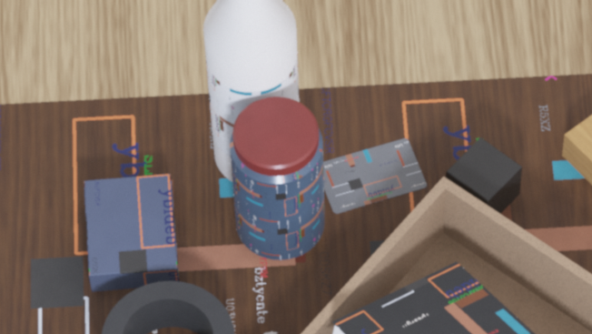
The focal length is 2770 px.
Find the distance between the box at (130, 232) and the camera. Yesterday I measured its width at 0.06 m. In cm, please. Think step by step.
Real span ≈ 6.0 cm (from the question)
Opposite edges: (87, 236), (175, 229)
Span in the image = √((175 - 87)² + (236 - 229)²) = 88 px
Distance = focal length × real span / span in the image = 2770 × 6.0 / 88 = 188.9 cm
